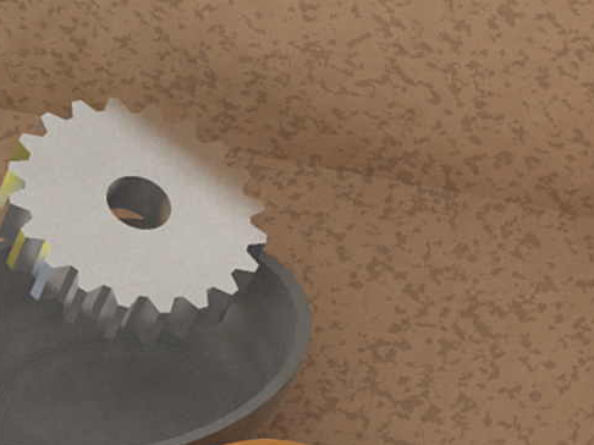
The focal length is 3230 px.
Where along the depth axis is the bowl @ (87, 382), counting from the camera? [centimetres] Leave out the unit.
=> 71
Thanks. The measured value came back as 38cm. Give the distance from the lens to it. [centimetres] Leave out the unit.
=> 38
